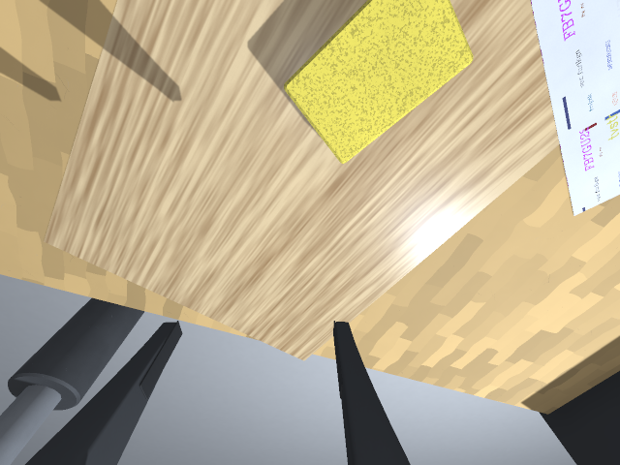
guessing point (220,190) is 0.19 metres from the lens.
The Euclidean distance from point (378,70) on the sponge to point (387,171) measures 0.09 metres.
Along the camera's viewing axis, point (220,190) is 0.24 metres out.
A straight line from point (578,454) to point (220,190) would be 0.65 metres long.
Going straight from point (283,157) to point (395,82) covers 0.1 metres.
